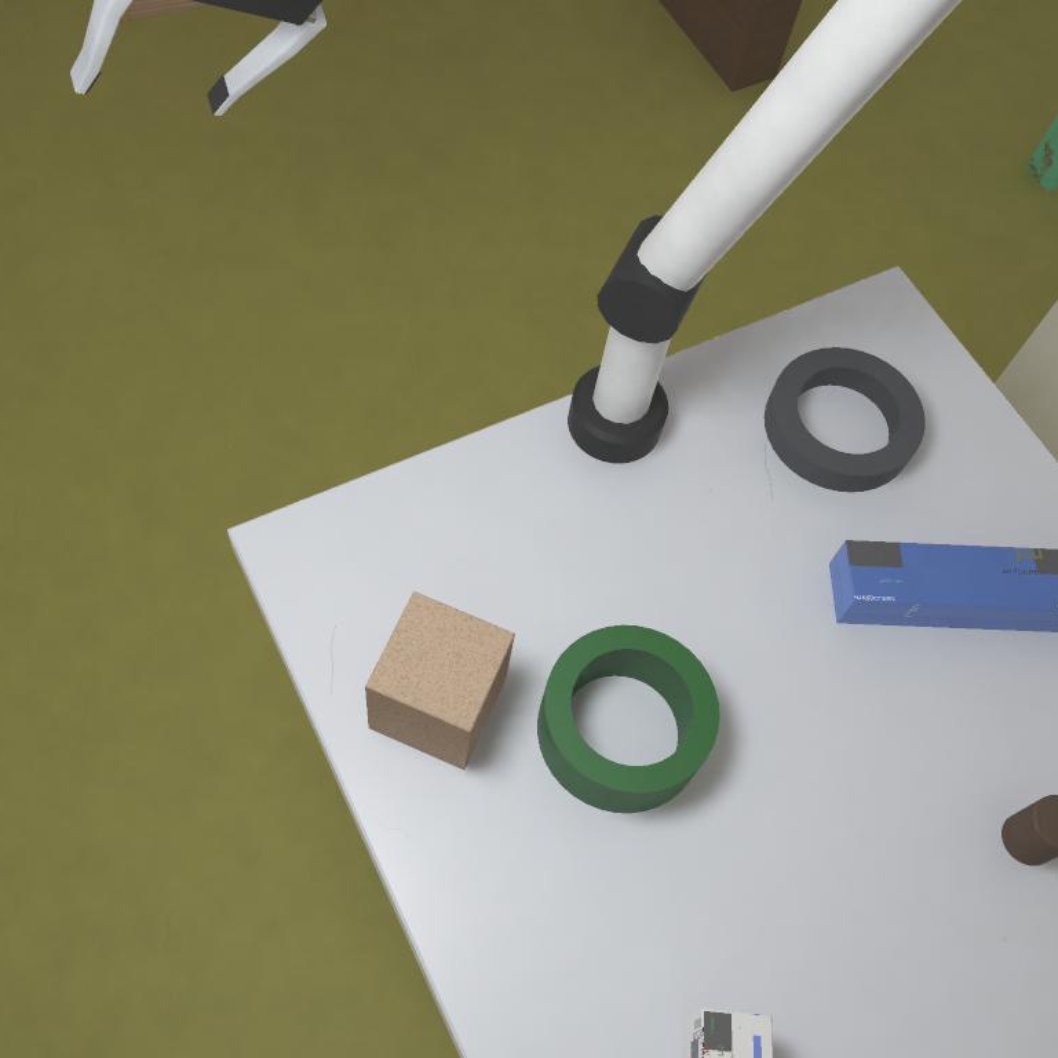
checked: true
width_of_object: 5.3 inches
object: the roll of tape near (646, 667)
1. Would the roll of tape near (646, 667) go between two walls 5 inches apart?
No
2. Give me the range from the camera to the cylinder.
36.1 inches
